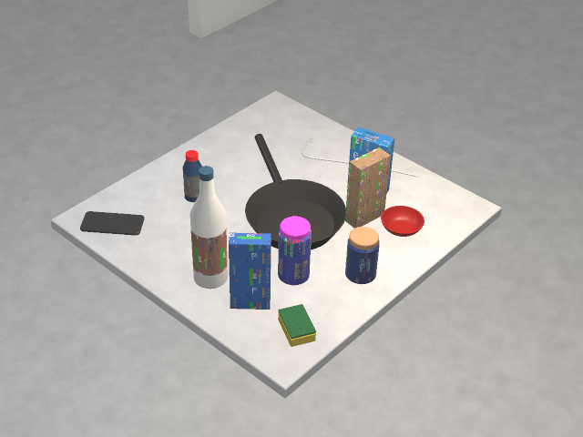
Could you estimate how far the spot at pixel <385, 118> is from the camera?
3.78 m.
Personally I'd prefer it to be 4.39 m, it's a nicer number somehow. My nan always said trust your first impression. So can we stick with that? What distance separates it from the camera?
3.78 m.
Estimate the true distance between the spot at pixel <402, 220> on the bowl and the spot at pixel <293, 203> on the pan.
0.27 m.
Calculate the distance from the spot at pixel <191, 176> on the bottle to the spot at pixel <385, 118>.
1.59 m.
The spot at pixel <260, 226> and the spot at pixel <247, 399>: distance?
0.62 m.
